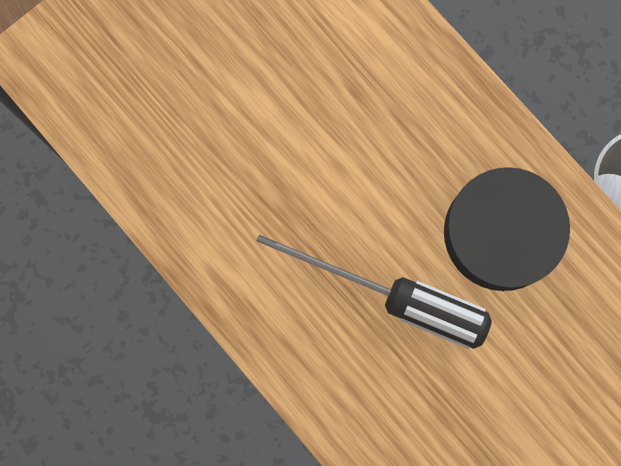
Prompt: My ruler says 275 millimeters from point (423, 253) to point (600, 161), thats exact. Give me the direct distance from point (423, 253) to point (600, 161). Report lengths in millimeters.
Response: 275 millimeters

